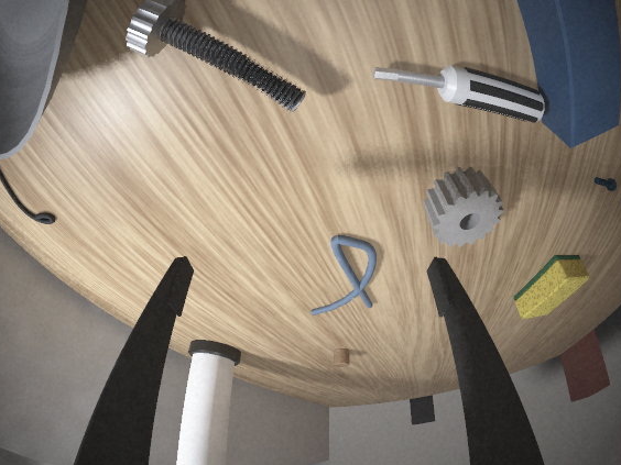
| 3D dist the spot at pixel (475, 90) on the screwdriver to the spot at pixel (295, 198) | 118 millimeters |
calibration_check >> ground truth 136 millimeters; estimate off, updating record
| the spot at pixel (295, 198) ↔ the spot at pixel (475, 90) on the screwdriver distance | 136 millimeters |
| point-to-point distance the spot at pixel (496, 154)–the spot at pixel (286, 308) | 275 millimeters |
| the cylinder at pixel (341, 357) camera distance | 425 millimeters |
